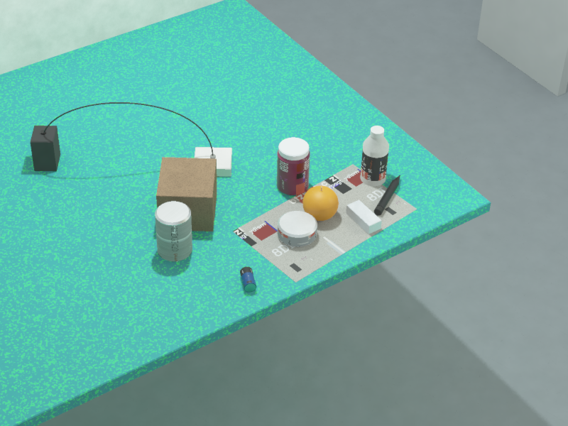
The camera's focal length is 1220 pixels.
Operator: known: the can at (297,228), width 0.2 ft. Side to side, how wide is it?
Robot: 0.2 ft
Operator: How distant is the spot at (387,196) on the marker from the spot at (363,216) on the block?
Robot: about 0.2 ft
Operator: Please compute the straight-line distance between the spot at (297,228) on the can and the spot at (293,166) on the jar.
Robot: about 0.4 ft
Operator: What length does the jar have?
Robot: about 0.3 ft
